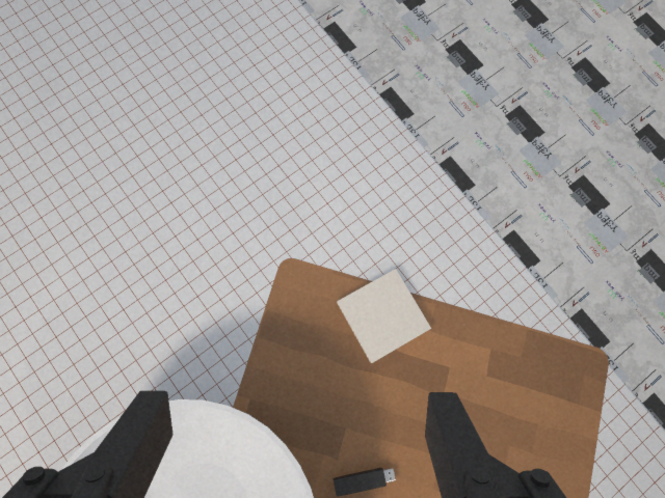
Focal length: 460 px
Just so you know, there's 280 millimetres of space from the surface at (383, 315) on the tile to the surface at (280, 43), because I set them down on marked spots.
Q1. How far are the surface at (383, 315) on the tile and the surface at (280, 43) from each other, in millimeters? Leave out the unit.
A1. 280

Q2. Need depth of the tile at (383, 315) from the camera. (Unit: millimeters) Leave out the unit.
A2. 387

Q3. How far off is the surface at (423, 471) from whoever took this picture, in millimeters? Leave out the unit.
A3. 368

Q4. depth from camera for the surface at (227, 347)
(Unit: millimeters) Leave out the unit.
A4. 384

